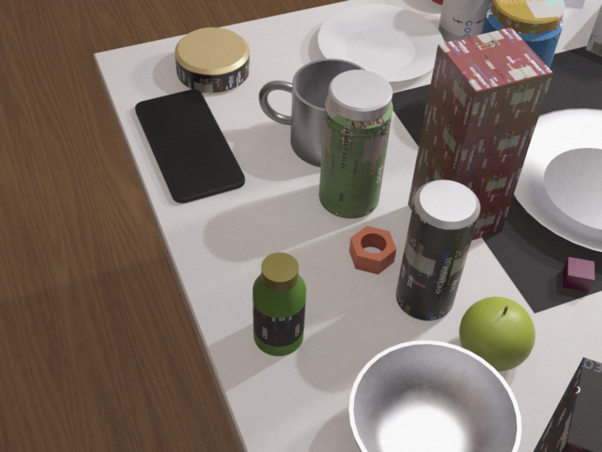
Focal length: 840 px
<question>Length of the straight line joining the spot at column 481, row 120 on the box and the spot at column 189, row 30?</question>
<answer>163.7 centimetres</answer>
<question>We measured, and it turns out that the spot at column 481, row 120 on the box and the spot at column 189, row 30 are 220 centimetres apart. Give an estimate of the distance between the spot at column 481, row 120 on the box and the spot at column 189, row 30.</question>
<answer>220 centimetres</answer>
